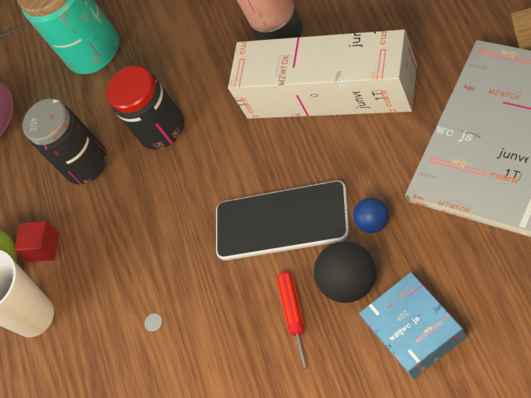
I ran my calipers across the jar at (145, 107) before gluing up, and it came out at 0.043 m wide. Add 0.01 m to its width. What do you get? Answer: 0.053 m.
